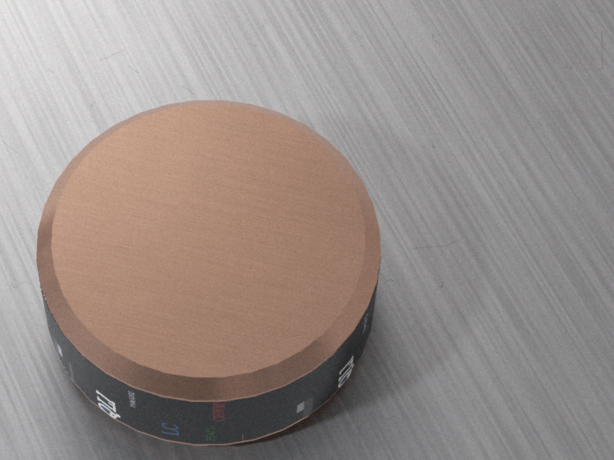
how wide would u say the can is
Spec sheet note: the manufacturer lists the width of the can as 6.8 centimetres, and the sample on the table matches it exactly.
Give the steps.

Physical size ~ 6.8 cm (given)
Answer: 6.8 cm
